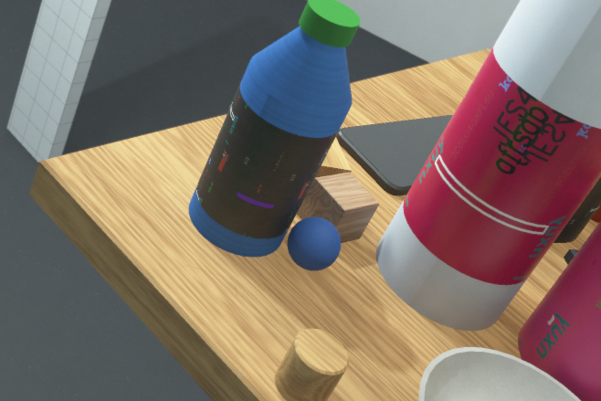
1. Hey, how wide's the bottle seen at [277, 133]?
5.9 cm.
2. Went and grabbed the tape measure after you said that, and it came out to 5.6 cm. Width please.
5.6 cm.
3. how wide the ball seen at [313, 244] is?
2.9 cm.
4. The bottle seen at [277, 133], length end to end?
14.9 cm.
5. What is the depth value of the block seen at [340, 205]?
53.4 cm.
